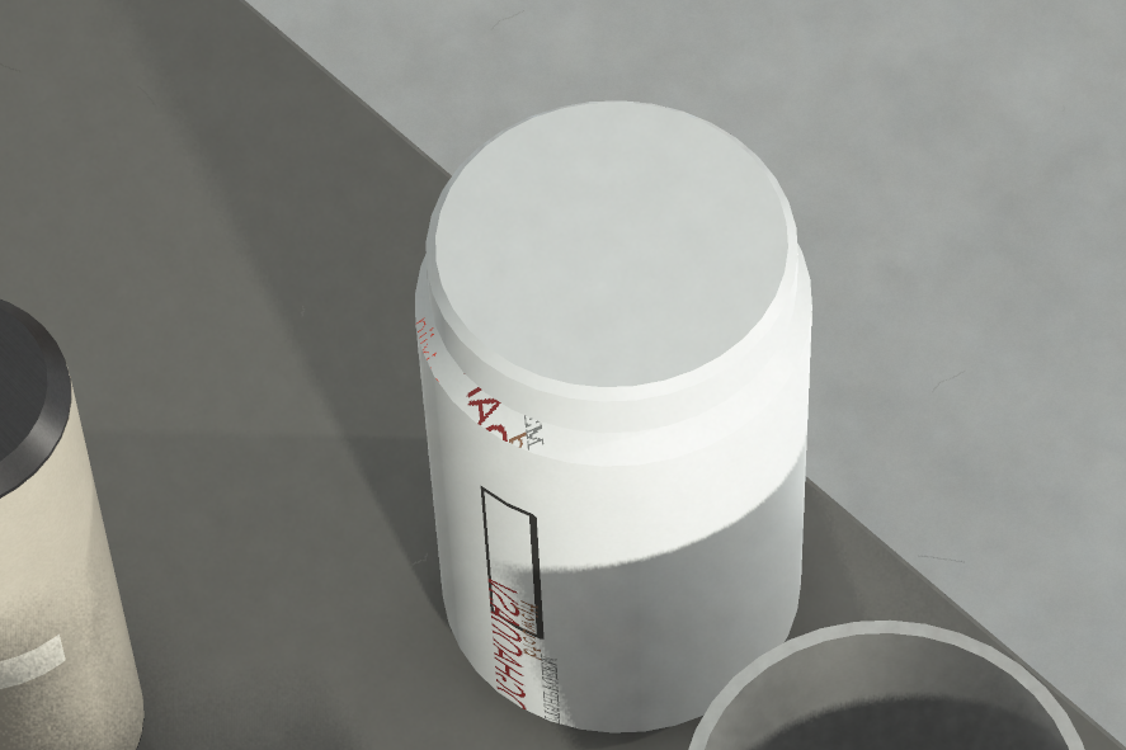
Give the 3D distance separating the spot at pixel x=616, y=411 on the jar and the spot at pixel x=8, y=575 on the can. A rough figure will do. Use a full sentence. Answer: Measured point to point, the spot at pixel x=616, y=411 on the jar and the spot at pixel x=8, y=575 on the can are 0.12 meters apart.
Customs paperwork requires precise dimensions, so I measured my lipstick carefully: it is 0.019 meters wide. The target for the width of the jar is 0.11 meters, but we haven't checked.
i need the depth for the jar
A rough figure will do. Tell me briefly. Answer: The depth of the jar is 0.8 meters.
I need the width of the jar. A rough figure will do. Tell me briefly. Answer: The jar has a width of 0.08 meters.
